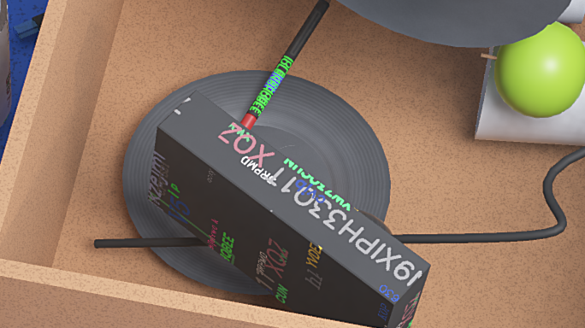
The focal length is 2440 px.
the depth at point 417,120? 166 centimeters
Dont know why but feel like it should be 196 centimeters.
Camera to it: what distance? 166 centimeters
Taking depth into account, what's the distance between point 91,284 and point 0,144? 33 centimeters
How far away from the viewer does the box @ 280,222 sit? 143 centimeters
